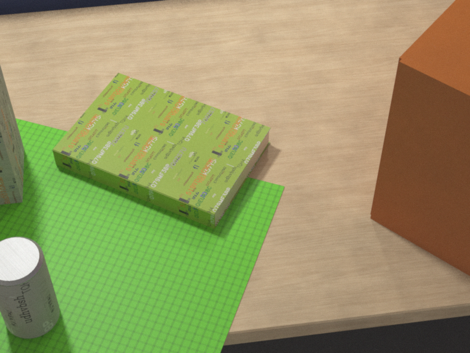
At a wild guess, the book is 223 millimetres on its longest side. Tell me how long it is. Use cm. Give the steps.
Depth ≈ 121.1 cm
Opposite edges: (83, 113), (246, 179)
Span in the image = √((246 - 83)² + (179 - 113)²) = 176 px
Focal length ≈ 870 px
Real span = depth · span in the image / focal length = 121.1 · 176 / 870 = 24.5 cm
